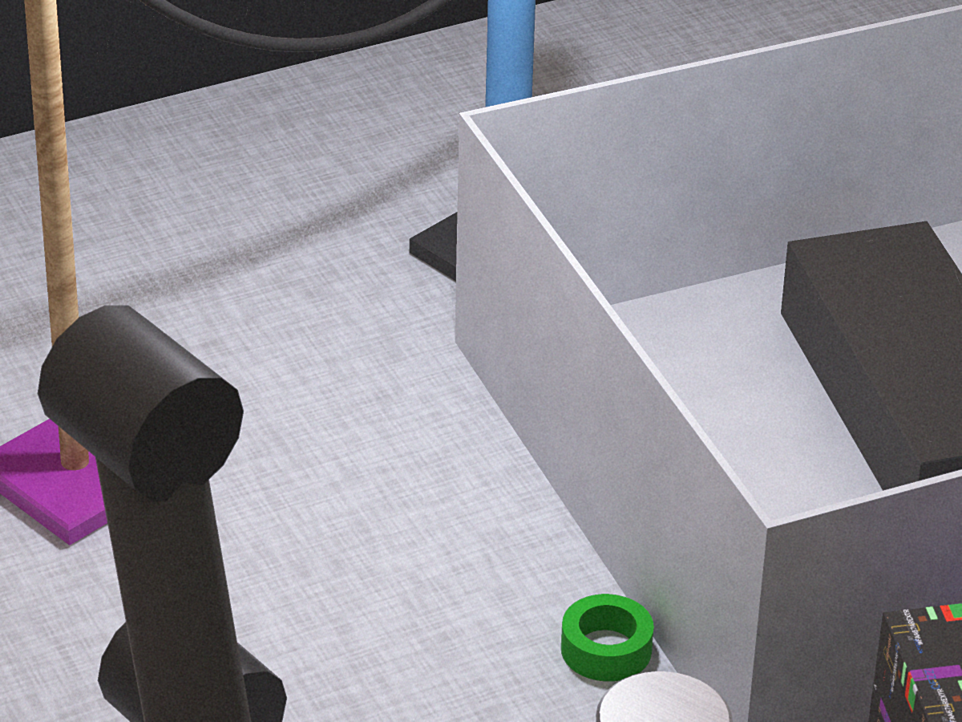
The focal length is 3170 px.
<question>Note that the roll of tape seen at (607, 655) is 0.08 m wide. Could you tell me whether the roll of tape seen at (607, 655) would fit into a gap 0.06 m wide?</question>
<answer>no</answer>
